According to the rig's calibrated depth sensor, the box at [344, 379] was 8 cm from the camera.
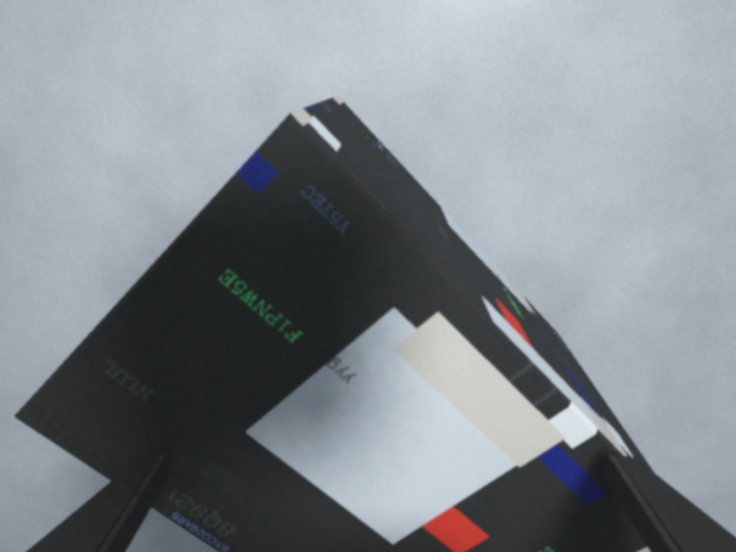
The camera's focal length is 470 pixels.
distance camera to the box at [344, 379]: 8 cm
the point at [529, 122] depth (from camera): 13.5 cm
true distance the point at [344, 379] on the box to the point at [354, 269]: 2 cm
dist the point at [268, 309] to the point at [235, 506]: 4.5 cm
